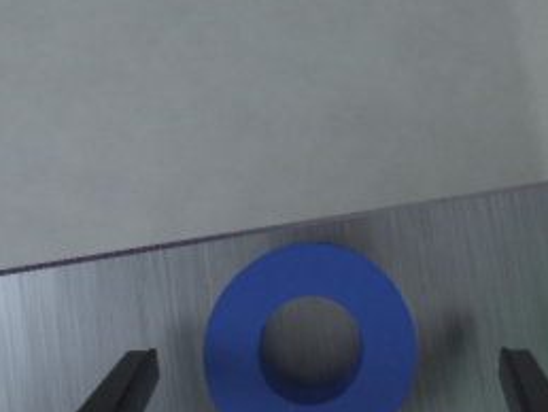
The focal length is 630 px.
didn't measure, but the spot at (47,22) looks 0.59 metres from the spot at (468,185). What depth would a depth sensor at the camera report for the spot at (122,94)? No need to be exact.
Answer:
Approx. 1.09 metres.
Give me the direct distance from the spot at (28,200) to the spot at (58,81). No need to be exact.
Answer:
Approx. 0.2 metres.
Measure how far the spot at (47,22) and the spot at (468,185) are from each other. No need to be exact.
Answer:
Approx. 0.76 metres.
